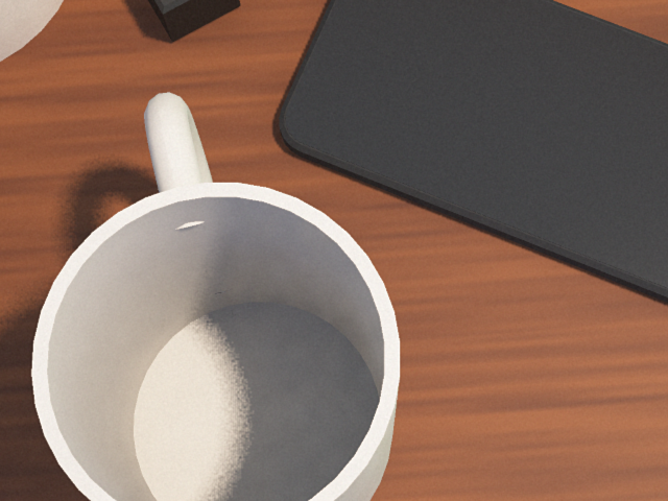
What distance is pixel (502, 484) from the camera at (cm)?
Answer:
37.5
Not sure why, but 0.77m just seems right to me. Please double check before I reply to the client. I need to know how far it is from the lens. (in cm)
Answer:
37.5
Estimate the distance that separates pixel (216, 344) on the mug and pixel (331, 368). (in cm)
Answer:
3.2
